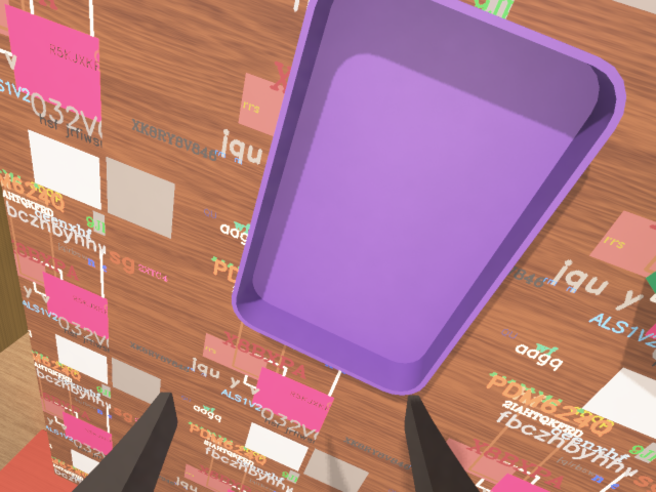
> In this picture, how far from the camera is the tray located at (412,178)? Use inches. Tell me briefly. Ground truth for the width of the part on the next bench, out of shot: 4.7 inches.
Somewhere near 9.2 inches.
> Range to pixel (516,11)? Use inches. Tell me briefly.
Estimated at 7.3 inches.
